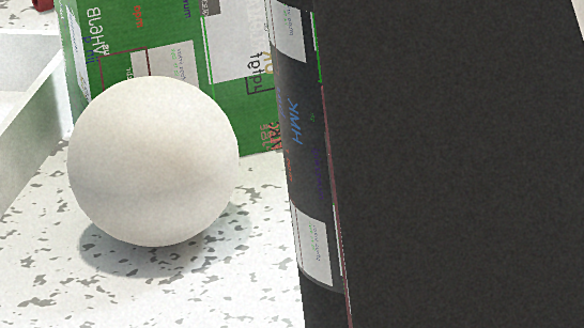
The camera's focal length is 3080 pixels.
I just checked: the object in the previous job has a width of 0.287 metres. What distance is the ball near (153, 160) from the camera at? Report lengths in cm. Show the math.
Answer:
Actual size: about 6.6 cm
Edge pixels: (92, 221), (213, 100)
Size in pixels = sqrt((213 - 92)^2 + (221 - 100)^2) = 171 px
Distance from the camera = focal length * actual size / size in pixels = 3080 * 6.6 / 171 = 118.9 cm
